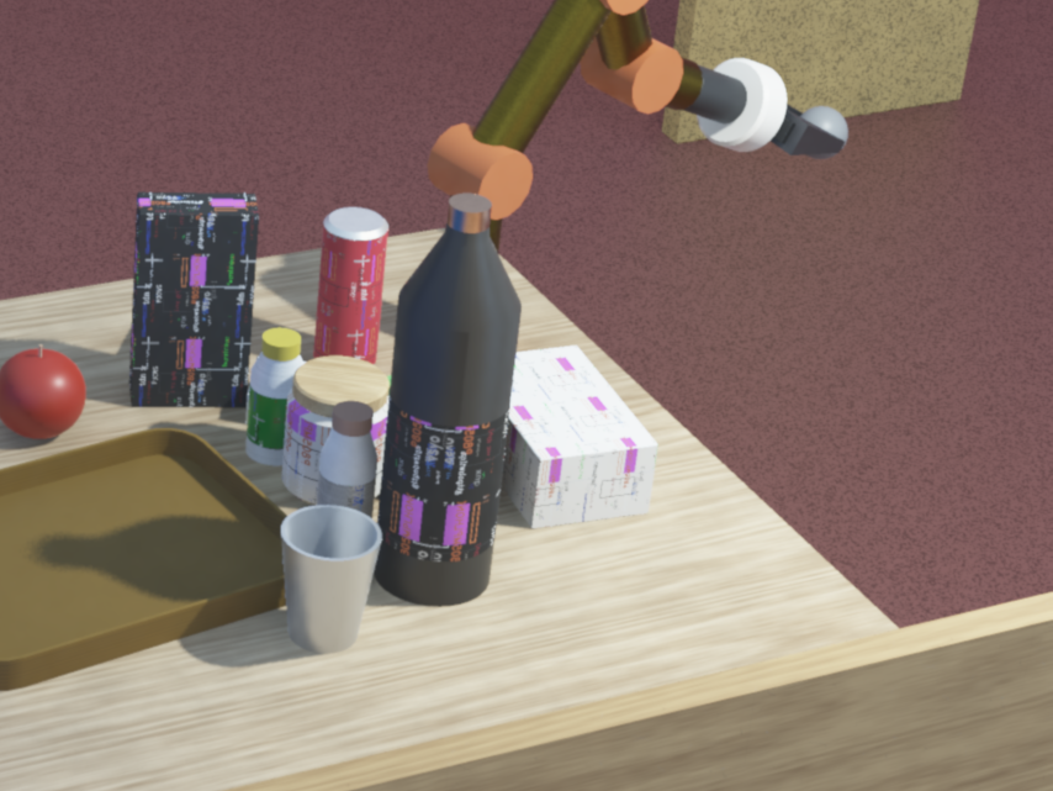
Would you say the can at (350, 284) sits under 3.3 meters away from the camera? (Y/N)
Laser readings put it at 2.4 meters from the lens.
Y
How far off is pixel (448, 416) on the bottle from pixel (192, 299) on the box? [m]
0.3 meters
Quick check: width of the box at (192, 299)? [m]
0.1 meters
